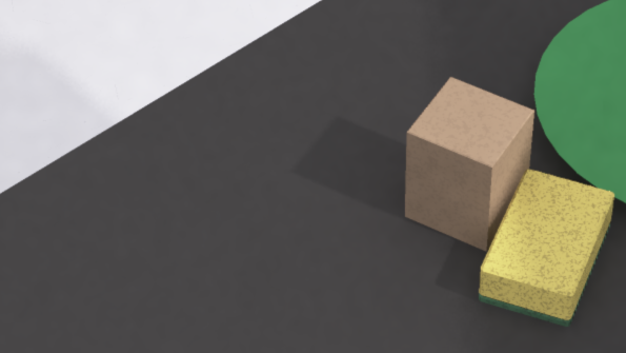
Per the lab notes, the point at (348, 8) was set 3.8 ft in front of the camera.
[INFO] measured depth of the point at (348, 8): 3.8 ft.
